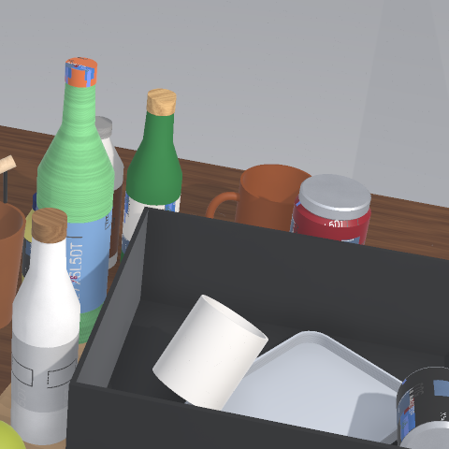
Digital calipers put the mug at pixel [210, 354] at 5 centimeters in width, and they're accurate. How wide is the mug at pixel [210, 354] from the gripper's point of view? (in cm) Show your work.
Physical size ≈ 5.0 cm (your figure)
So the width is 5.0 cm.
